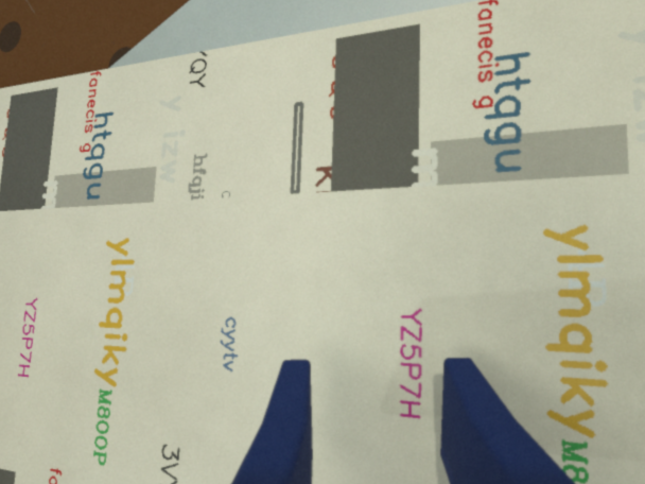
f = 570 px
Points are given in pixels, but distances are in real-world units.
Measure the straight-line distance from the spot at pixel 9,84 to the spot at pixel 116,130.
6.2 cm.

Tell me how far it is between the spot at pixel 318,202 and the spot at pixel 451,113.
4 cm.

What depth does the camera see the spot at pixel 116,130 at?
18.3 cm.

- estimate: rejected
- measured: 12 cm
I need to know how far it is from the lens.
12 cm.

